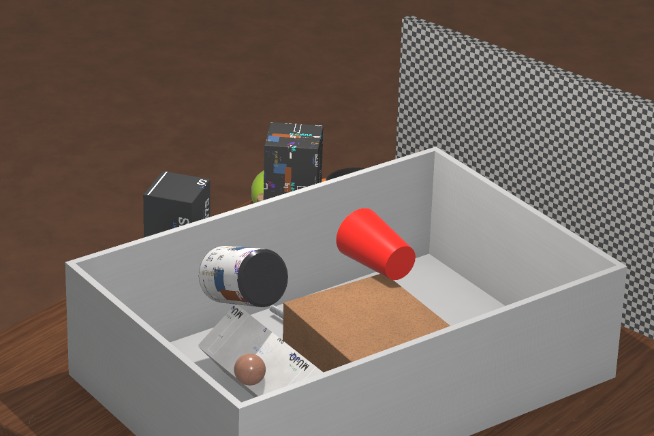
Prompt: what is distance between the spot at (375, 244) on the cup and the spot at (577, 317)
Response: 0.29m.

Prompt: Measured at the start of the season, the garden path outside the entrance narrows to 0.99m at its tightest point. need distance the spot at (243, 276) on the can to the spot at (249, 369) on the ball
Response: 0.12m.

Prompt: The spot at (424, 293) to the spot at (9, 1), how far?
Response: 2.79m.

